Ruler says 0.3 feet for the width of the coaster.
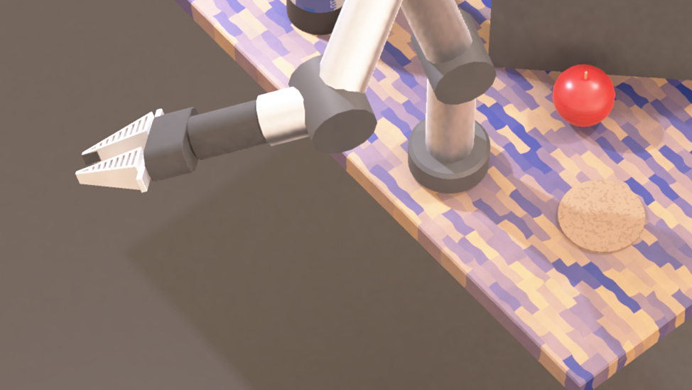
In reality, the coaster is 0.3 feet wide.
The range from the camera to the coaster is 10 feet.
